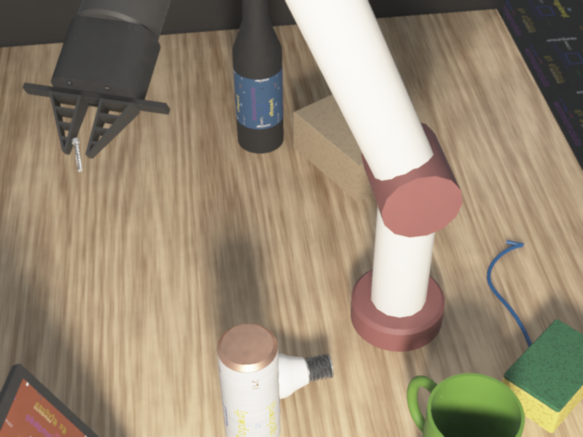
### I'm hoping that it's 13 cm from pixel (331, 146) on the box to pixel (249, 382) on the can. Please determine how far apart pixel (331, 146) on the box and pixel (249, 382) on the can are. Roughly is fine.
roughly 40 cm

